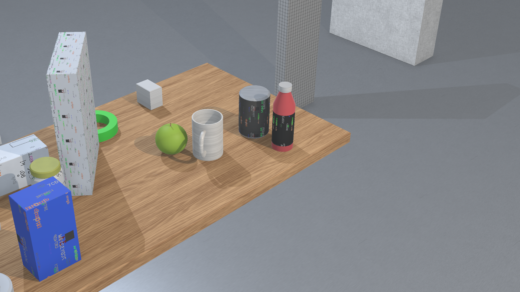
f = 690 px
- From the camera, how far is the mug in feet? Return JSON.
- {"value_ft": 5}
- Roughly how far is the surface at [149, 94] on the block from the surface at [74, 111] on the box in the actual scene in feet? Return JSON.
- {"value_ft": 1.3}
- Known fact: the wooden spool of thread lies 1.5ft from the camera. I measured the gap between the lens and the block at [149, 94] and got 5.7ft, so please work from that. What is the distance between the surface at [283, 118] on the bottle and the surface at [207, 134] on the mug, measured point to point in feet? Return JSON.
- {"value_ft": 0.6}
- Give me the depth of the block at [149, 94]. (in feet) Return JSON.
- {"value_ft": 5.7}
